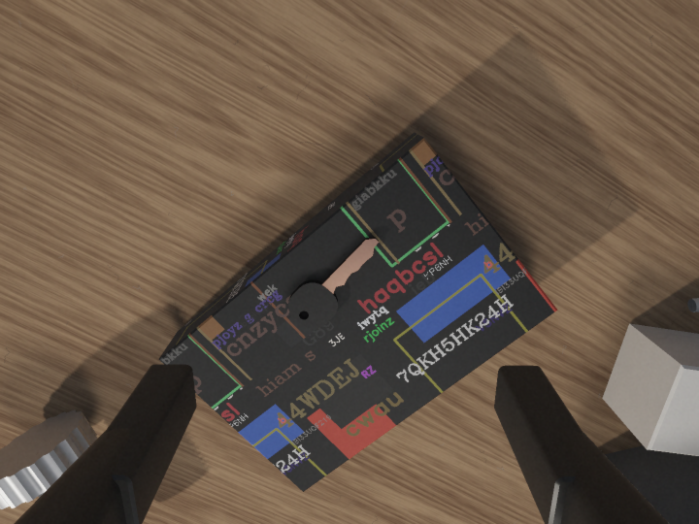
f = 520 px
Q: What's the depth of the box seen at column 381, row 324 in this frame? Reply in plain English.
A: Its depth is about 0.222m.
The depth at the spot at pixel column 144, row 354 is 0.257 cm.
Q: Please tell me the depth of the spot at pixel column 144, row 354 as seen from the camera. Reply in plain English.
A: It looks closer to 0.257m, so I'd double-check that 0.257 cm.
